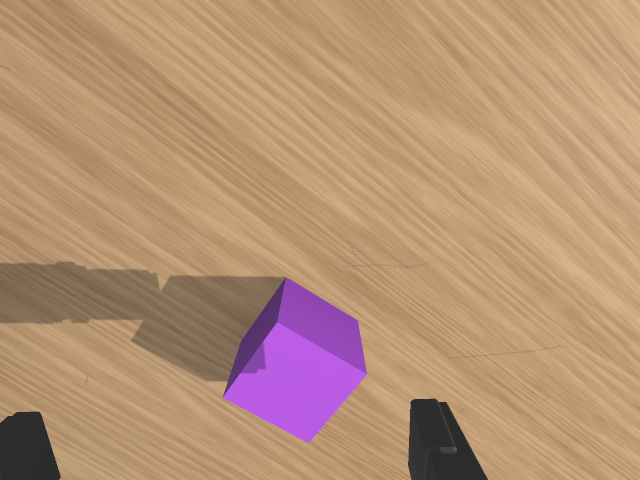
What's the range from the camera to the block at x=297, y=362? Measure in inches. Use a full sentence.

The block at x=297, y=362 sits 6 in from the camera.

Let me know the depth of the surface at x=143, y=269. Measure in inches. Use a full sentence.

The distance from the camera to the surface at x=143, y=269 is 7.2 in.

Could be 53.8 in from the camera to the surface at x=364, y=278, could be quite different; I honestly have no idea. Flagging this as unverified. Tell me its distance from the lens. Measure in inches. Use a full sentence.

Along the camera's viewing axis, the surface at x=364, y=278 is 7.3 in out.

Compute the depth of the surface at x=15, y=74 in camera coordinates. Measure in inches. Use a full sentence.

The surface at x=15, y=74 is at a depth of 6.2 in.

